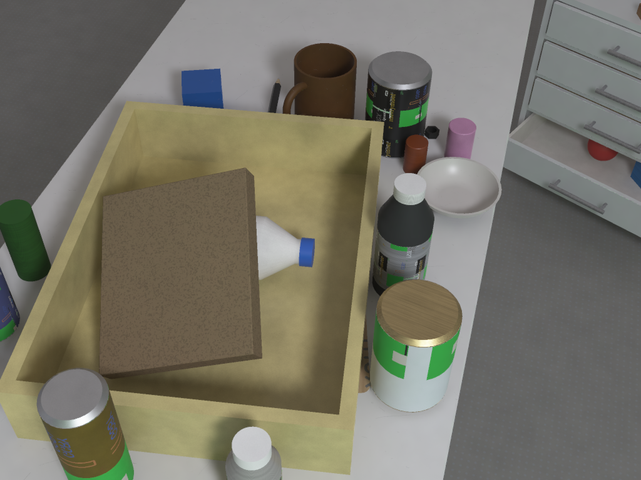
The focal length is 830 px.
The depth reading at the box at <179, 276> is 769 mm.
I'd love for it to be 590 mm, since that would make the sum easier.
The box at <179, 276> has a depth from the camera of 769 mm.
